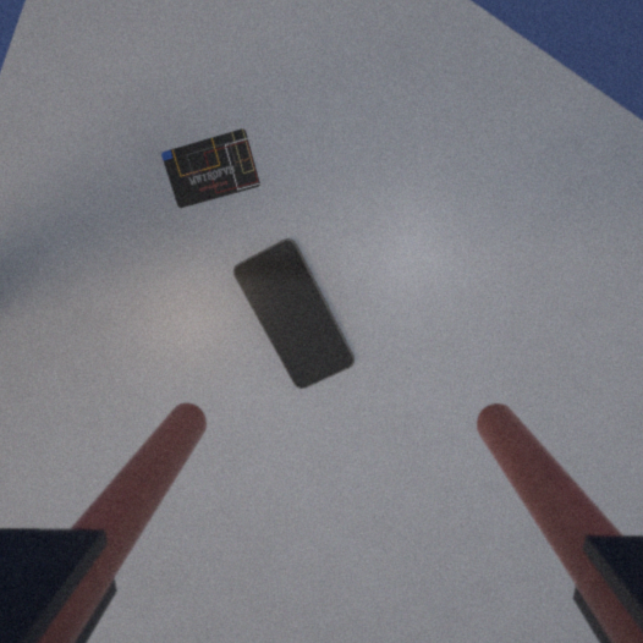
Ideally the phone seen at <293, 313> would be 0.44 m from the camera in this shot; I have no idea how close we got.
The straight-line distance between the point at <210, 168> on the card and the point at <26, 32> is 0.2 m.
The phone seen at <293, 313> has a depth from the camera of 0.4 m.
